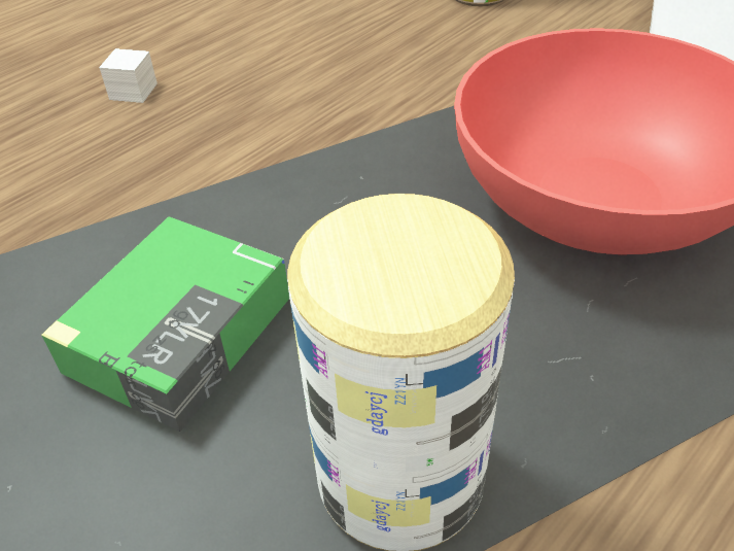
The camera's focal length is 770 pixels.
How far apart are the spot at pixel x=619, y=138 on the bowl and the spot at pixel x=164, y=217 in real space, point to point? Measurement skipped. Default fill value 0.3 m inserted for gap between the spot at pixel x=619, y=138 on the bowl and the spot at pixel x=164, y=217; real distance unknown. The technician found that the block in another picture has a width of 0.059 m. 0.266 m
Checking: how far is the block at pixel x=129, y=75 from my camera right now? 0.498 m
